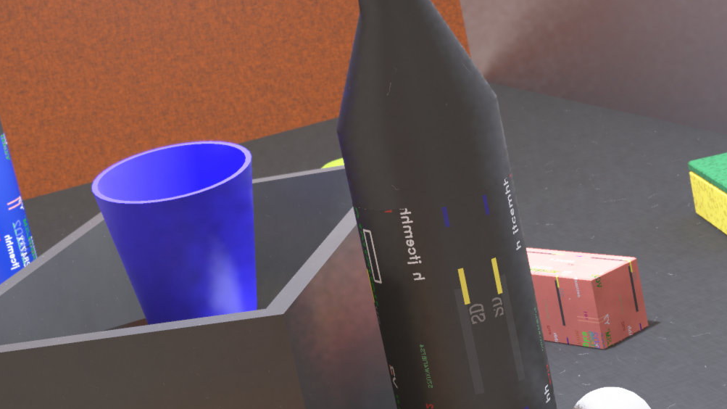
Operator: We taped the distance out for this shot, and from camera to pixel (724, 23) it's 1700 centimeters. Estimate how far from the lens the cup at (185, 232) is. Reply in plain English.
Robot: 84 centimeters, roughly.
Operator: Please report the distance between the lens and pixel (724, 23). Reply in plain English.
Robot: 1700 centimeters can't be right. It looks like about 135 centimeters.
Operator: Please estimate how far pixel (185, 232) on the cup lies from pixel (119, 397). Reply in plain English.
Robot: Roughly 13 centimeters.
